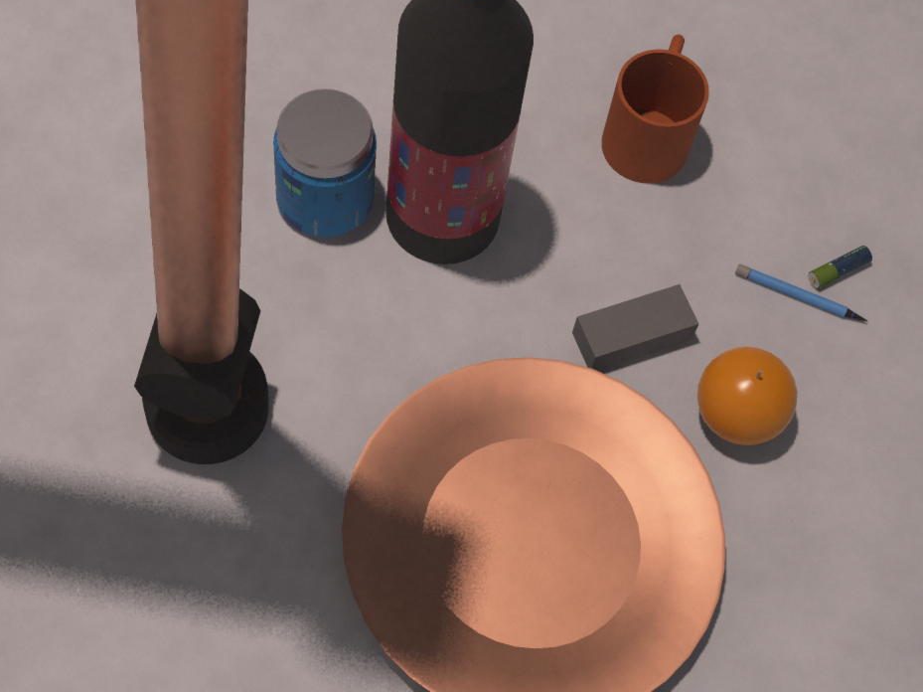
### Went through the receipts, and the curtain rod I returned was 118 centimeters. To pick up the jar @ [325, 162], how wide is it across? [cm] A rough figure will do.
7 centimeters wide.

